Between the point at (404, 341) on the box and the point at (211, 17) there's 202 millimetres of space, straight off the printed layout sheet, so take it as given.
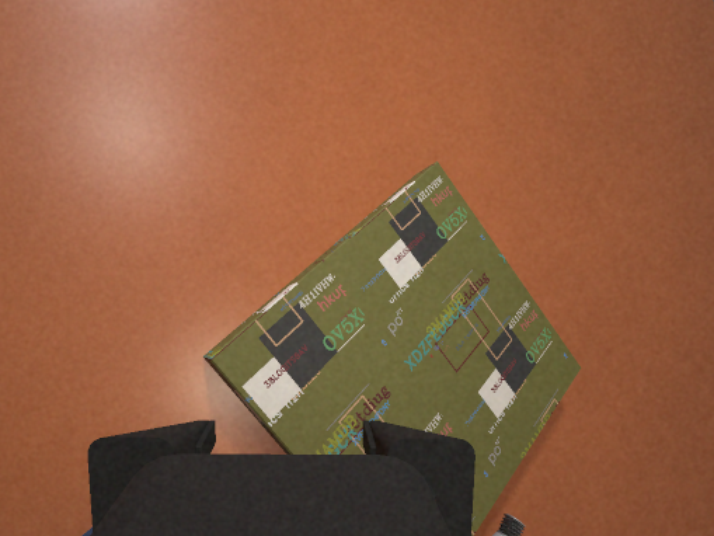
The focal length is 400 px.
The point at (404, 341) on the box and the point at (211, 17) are 202 millimetres apart.
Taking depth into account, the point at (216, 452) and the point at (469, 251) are 173 millimetres apart.
